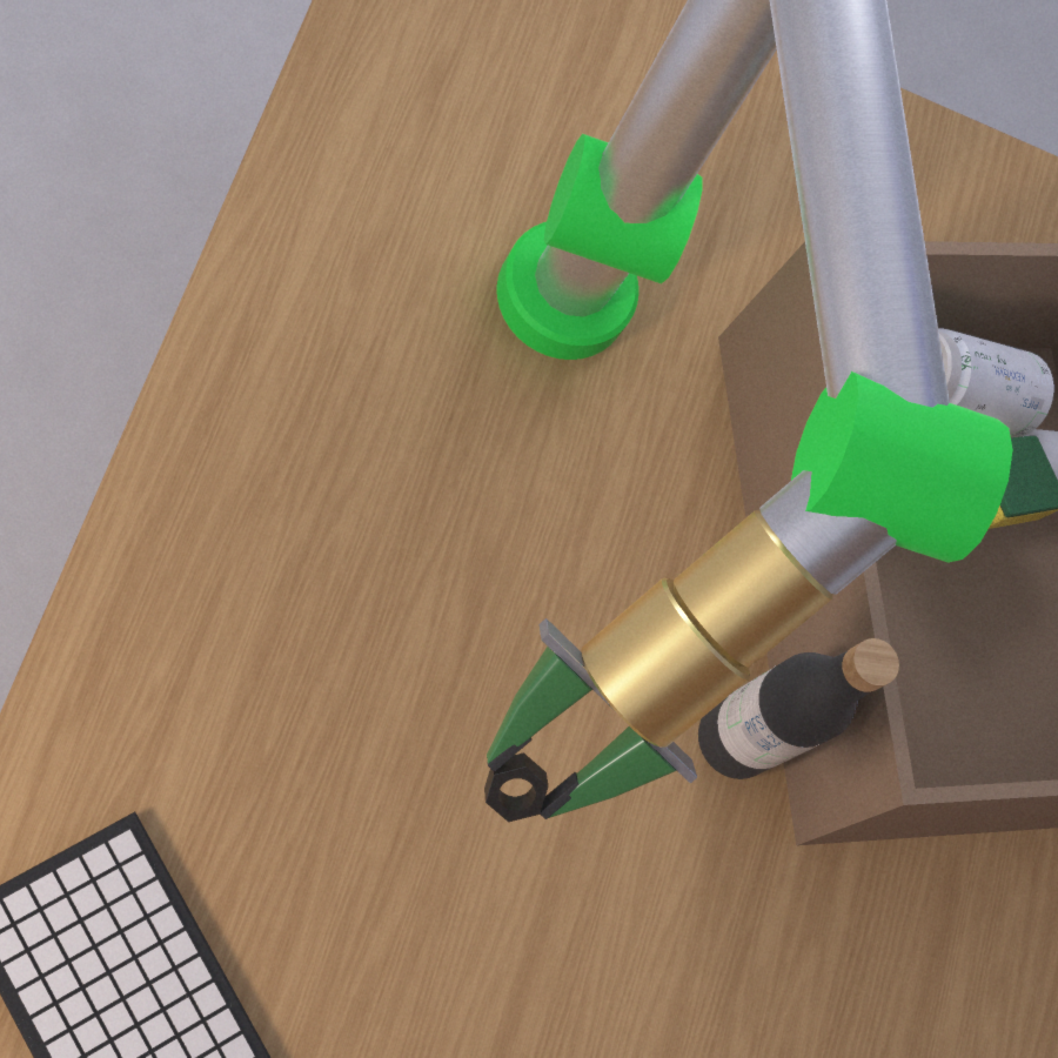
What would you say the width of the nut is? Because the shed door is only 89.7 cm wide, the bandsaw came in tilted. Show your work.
Depth: about 105.5 cm
Edge pixels: (496, 770), (541, 809)
Size in pixels = sqrt((541 - 496)^2 + (809 - 770)^2) = 60 px
Focal length: about 1870 px
Actual size = depth * size in pixels / focal length = 105.5 * 60 / 1870 = 3.4 cm
